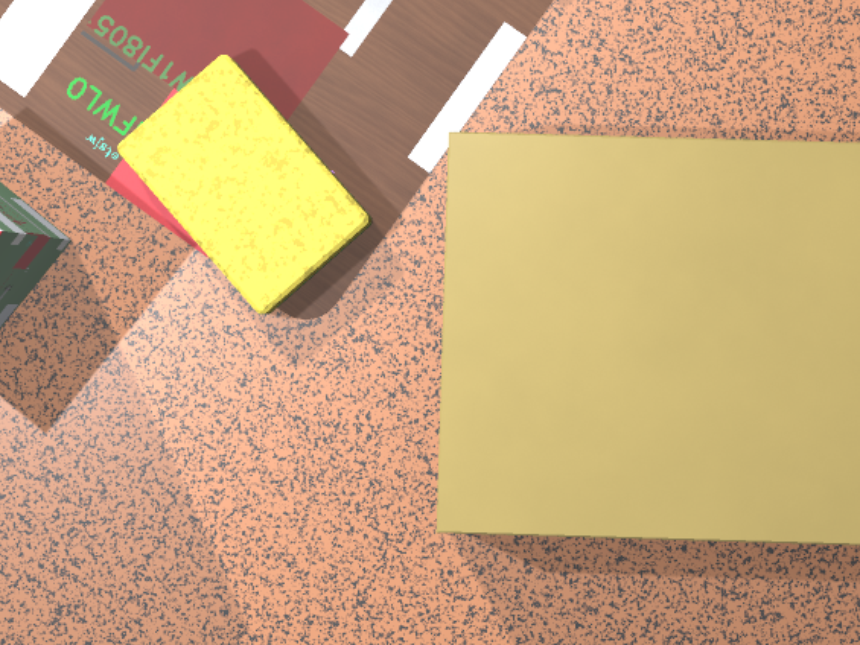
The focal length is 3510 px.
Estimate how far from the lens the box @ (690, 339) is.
1.56 m
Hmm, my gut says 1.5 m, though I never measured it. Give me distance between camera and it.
1.56 m
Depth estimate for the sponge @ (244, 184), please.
1.62 m
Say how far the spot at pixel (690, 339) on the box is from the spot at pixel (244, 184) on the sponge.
0.22 m
